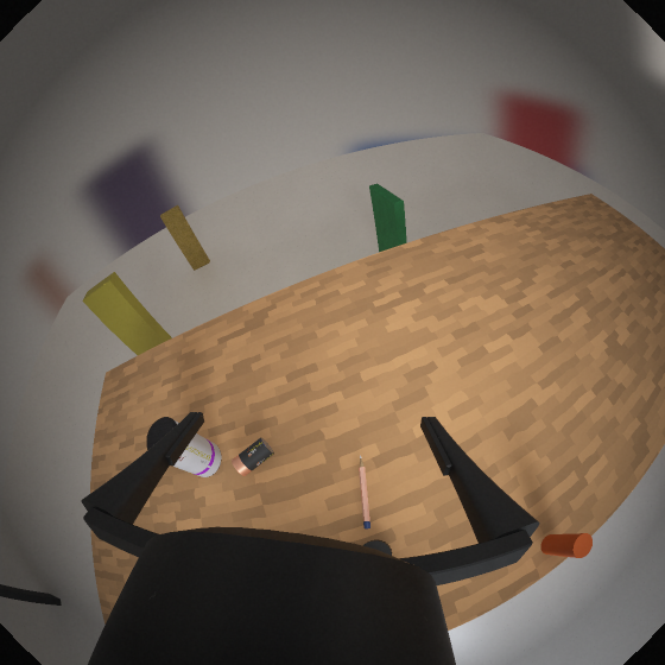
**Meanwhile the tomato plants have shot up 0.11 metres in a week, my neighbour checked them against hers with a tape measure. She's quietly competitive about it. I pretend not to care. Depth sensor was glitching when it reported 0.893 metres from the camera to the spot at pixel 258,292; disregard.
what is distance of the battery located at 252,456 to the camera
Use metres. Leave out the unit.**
0.368

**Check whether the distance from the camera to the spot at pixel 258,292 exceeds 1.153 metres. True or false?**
true

